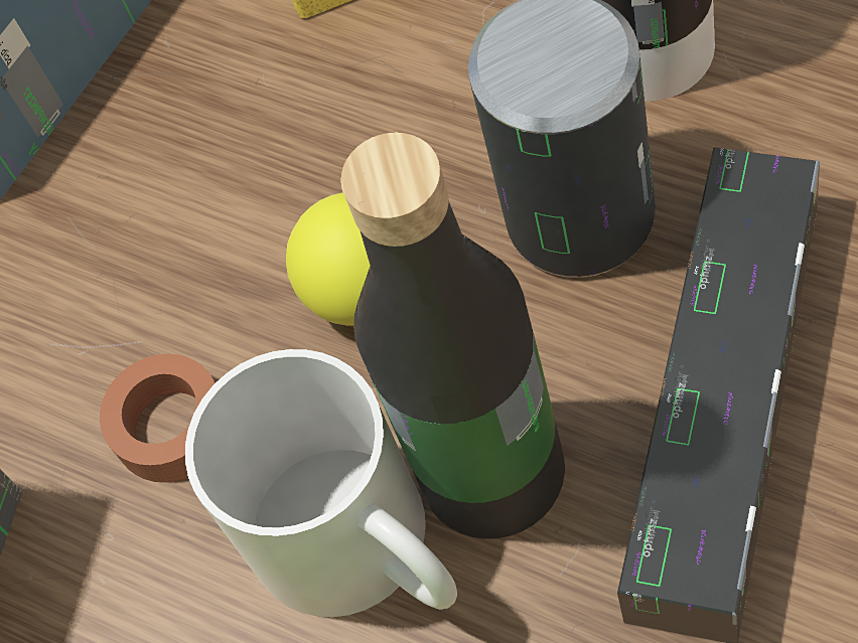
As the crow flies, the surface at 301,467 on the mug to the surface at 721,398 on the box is 17.8 centimetres.
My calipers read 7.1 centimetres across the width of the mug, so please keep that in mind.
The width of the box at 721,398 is 4.6 centimetres.
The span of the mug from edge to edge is 7.1 centimetres.
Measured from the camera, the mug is 73.6 centimetres away.
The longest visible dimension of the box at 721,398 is 20.1 centimetres.
